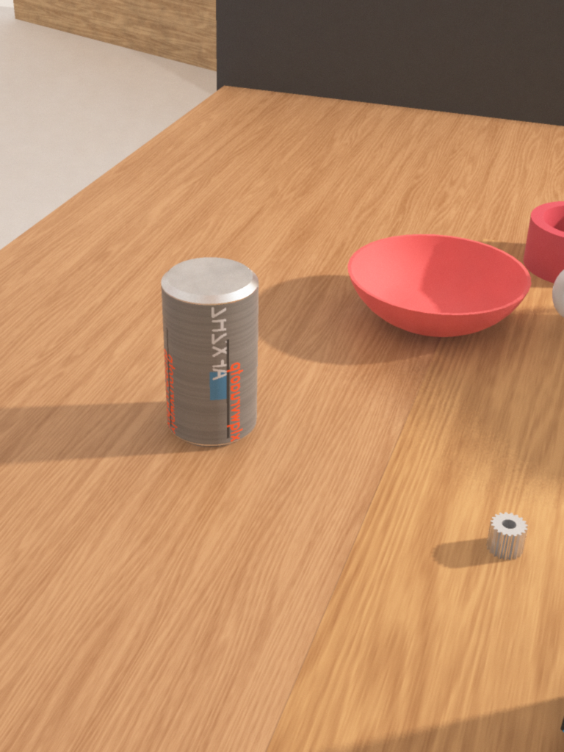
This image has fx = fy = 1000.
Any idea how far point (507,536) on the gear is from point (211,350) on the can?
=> 22.6 centimetres
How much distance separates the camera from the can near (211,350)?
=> 66.9 centimetres
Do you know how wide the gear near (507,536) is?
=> 2.2 centimetres
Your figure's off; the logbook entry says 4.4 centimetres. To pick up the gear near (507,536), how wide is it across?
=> 4.4 centimetres
